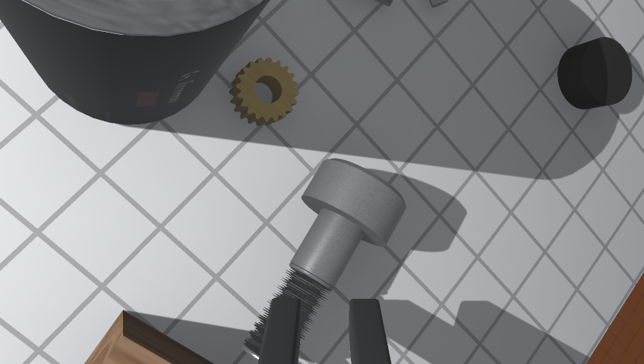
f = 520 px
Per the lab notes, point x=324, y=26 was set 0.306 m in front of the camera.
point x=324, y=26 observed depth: 0.306 m
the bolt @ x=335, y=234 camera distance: 0.264 m
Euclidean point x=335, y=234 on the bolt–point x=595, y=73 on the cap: 0.223 m
